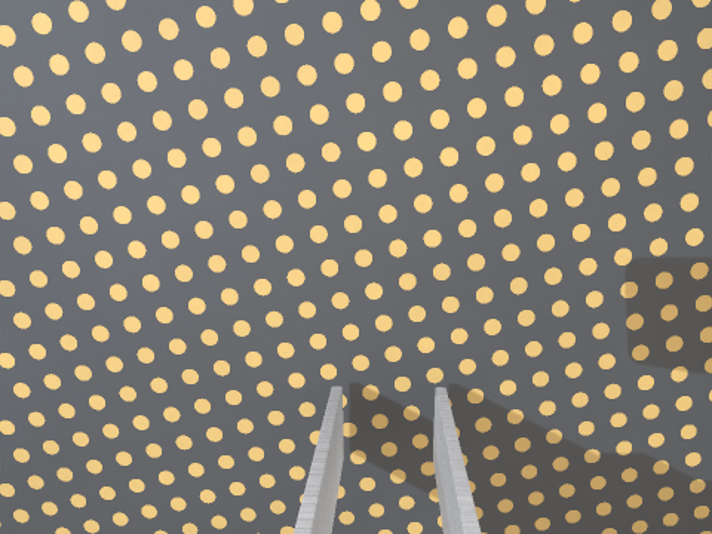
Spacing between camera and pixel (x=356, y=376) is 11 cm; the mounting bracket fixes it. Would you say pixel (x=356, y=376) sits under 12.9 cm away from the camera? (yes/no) Yes
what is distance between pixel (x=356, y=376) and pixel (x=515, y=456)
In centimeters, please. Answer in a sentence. From pixel (x=356, y=376) to pixel (x=515, y=456) it is 4.6 cm.
